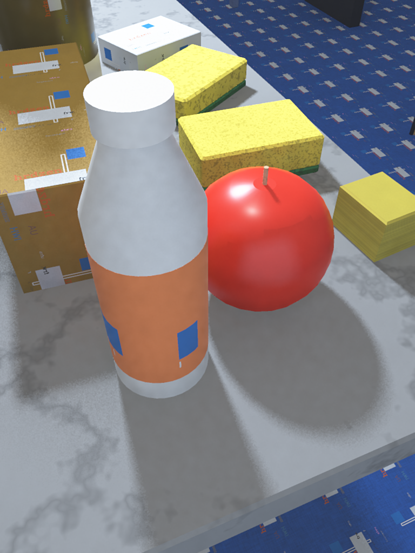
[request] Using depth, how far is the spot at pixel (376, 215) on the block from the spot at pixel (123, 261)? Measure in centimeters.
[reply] It comes to 18.6 cm.
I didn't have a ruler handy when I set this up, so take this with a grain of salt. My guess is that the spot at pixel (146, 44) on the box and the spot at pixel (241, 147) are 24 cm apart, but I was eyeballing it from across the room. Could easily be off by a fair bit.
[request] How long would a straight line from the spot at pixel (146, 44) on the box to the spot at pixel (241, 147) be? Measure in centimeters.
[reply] About 22.7 cm.
